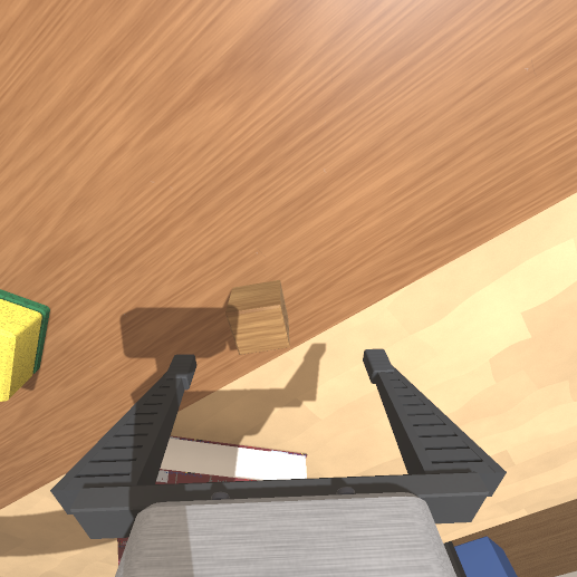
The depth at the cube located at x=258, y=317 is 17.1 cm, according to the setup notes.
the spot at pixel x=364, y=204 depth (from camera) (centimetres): 17.2
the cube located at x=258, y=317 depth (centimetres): 17.1
